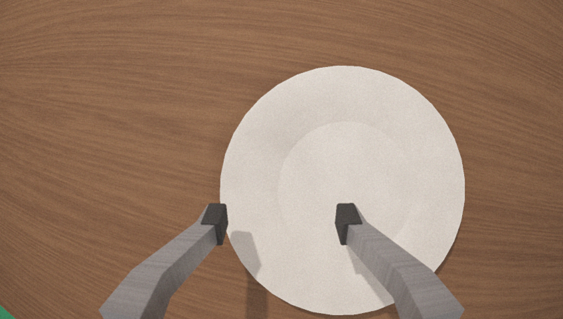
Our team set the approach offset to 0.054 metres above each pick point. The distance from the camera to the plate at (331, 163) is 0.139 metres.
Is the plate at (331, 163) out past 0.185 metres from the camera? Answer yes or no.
no
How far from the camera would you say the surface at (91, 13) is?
0.165 metres
